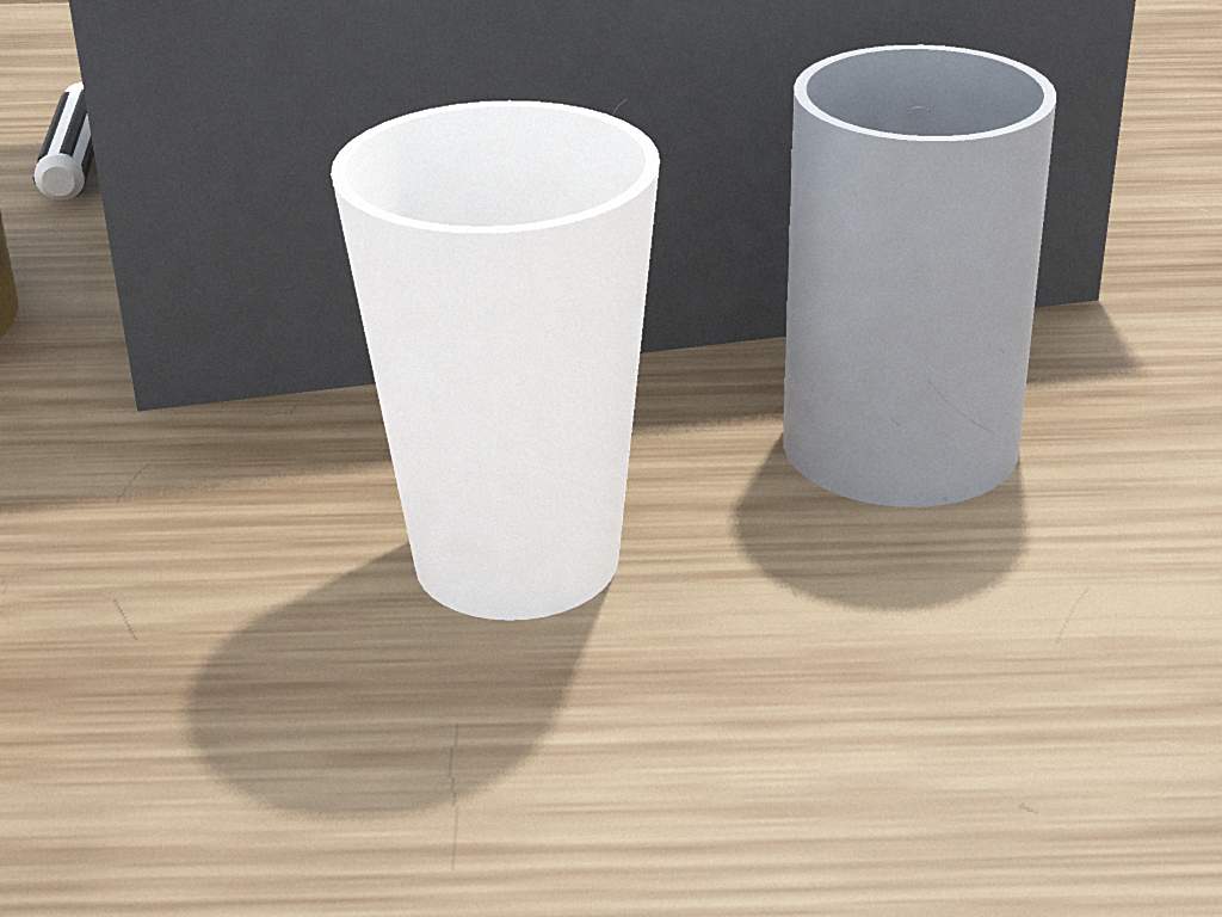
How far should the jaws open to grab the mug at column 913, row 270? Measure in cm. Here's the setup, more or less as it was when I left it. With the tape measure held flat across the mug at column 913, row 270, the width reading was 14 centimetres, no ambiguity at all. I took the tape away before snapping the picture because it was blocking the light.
14 centimetres

